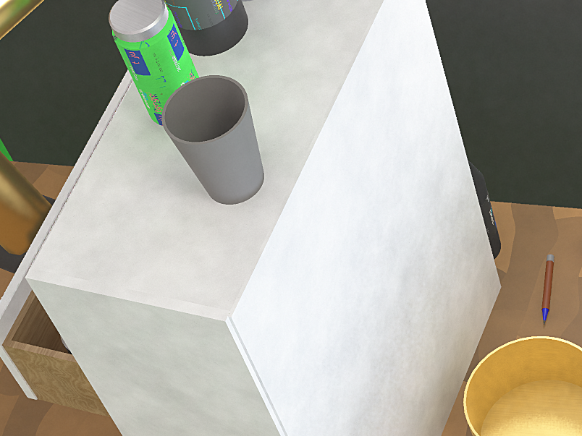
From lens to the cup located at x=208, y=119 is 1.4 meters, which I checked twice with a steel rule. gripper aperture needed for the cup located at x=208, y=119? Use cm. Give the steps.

Depth = 140.0 cm, as given
Opposite edges: (178, 149), (255, 132)
Apparent size = √((255 - 178)² + (149 - 132)²) = 79 px
Focal length ≈ 1880 px
Real size = depth · apparent size / focal length = 140.0 · 79 / 1880 = 5.9 cm
